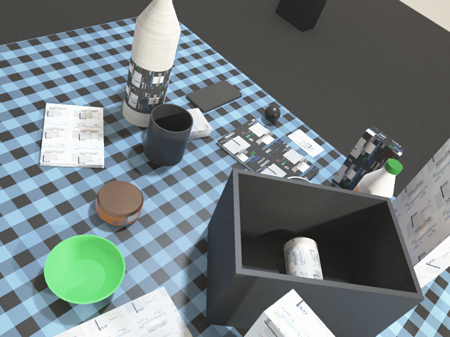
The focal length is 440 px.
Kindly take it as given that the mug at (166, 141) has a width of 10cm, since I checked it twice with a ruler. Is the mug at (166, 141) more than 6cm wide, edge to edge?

yes

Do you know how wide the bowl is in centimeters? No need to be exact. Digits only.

14

